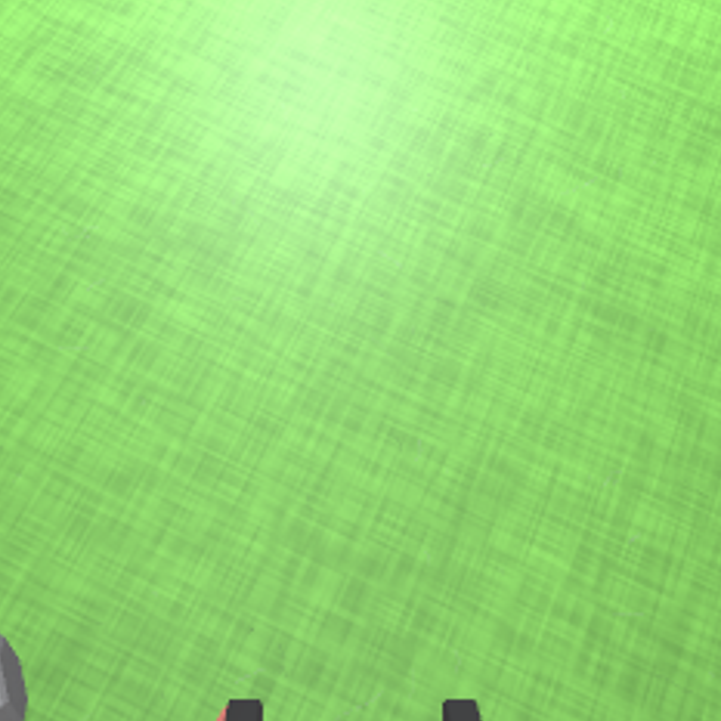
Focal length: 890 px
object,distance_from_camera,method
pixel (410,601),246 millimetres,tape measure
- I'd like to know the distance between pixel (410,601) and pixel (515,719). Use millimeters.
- 40 millimetres
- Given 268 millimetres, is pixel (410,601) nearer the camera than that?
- yes
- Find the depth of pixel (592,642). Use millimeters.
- 247 millimetres
